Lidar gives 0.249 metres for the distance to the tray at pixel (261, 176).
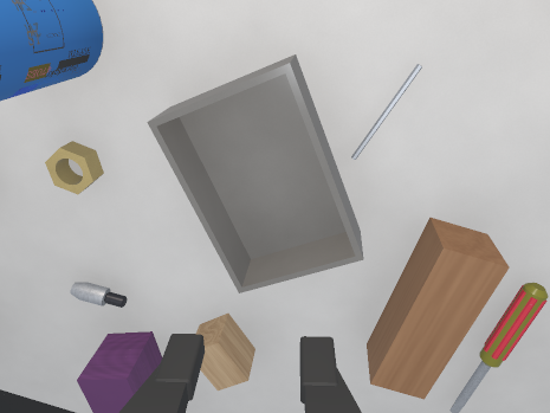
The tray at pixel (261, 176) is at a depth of 0.249 metres.
